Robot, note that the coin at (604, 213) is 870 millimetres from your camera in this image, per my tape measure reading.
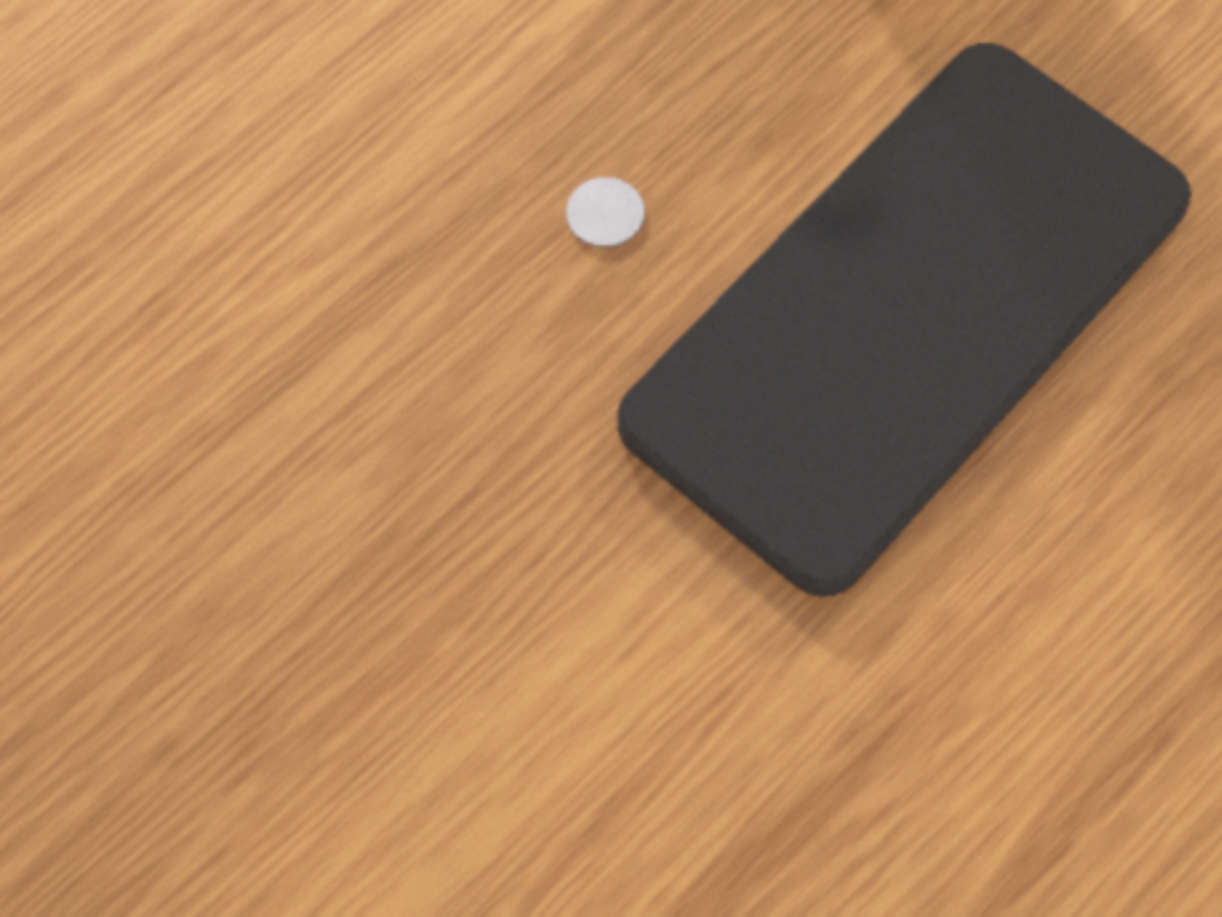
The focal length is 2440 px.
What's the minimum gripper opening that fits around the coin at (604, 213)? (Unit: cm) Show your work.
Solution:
Distance ≈ 87.0 cm (given)
Opposite edges: (566, 212), (642, 212)
Size in pixels = 642 - 566 = 76 px
True size = distance · size in pixels / focal length = 87.0 · 76 / 2440 = 2.7 cm
